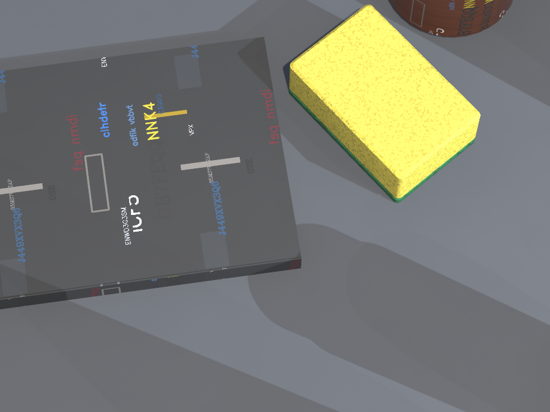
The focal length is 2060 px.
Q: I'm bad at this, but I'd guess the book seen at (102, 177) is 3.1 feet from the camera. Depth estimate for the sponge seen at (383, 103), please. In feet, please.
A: 4.1
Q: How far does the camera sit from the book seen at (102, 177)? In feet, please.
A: 4.1
